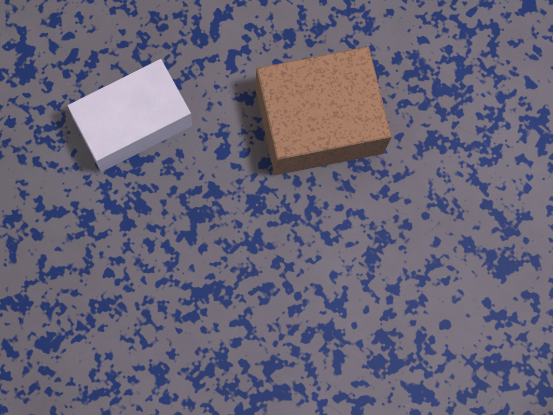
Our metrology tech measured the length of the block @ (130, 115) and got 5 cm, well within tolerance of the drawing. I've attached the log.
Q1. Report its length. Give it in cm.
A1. 5cm

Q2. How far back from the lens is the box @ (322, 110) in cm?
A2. Roughly 52.3cm

